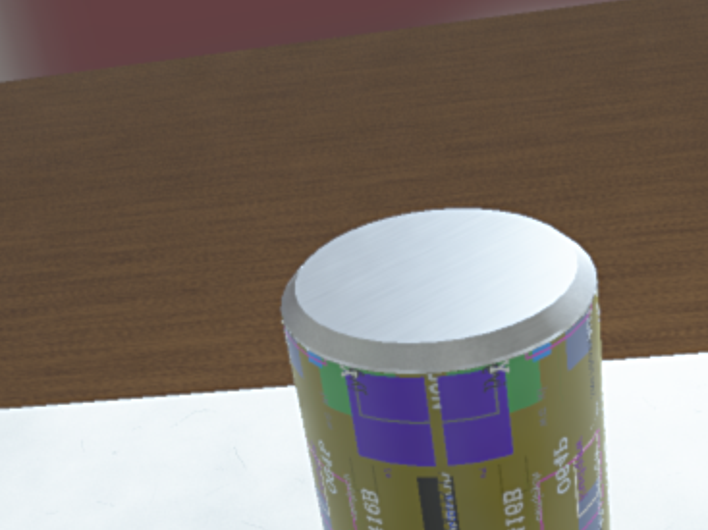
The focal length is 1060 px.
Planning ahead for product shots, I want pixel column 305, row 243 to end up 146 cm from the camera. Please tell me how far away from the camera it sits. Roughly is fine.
about 277 cm
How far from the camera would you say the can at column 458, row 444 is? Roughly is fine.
about 23 cm
